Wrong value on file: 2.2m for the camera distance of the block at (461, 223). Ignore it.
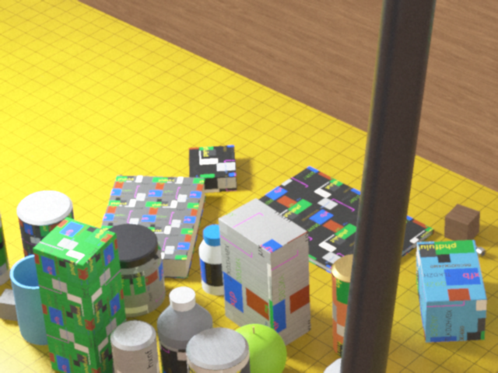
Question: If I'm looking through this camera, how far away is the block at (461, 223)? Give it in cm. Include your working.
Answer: True span ≈ 4.7 cm
Edge pixels: (444, 222), (478, 222)
Span in pixels = 478 - 444 = 34 px
Focal length ≈ 1620 px
Distance = focal length · true span / span in pixels = 1620 · 4.7 / 34 = 223.9 cm
